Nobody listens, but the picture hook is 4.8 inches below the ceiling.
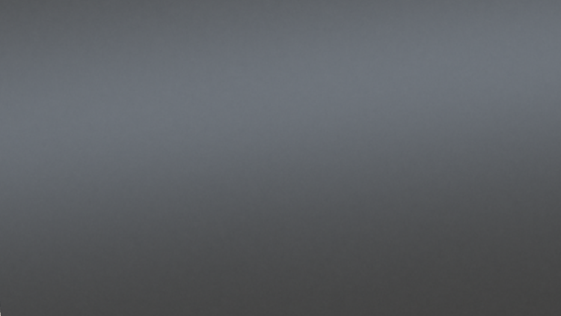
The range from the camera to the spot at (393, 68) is 15 inches.
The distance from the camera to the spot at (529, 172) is 15 inches.
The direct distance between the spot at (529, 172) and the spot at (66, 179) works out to 2.1 inches.
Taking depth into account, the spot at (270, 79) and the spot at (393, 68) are 0.5 inches apart.
